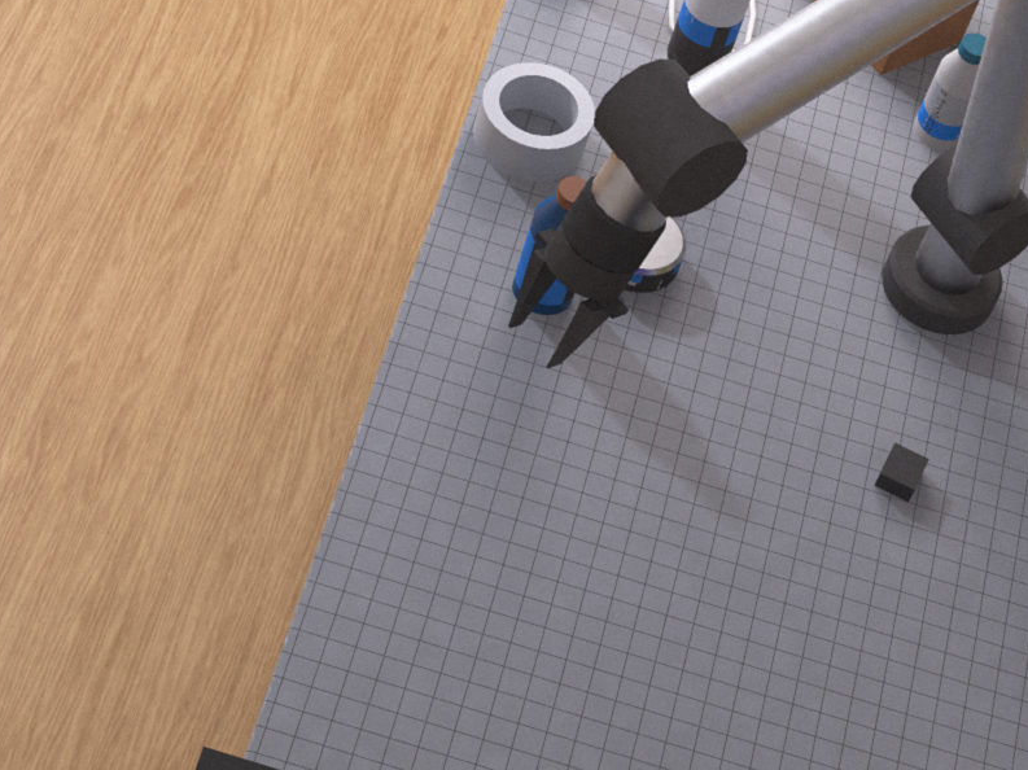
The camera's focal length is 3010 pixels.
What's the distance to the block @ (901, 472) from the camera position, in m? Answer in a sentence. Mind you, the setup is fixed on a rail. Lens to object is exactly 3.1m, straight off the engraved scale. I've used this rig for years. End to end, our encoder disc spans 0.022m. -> The depth is 3.1m.
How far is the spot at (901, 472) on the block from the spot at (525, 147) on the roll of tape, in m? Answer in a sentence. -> I get 0.5m.
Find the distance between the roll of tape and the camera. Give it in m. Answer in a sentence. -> That's 3.2m.
